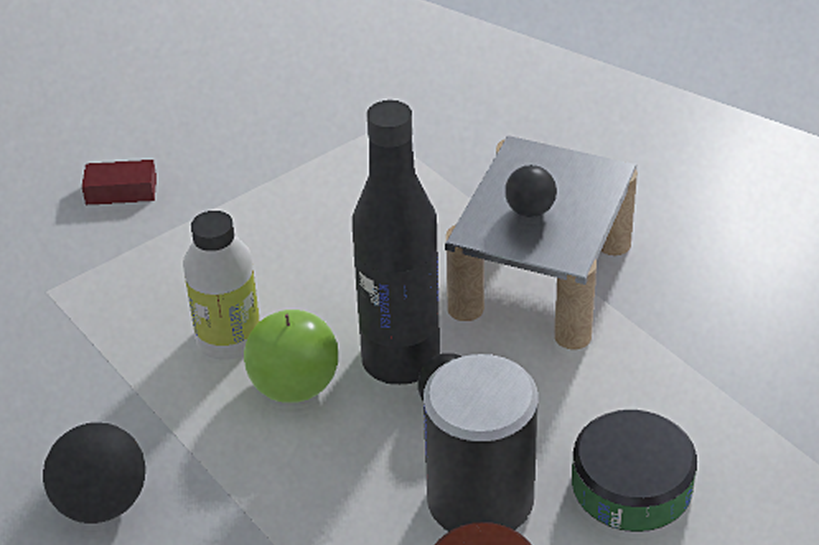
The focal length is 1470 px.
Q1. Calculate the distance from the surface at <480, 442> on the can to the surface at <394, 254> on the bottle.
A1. 15.8 centimetres.

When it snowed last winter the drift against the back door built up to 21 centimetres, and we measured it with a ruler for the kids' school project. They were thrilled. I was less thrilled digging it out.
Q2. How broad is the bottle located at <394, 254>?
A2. 5.7 centimetres.

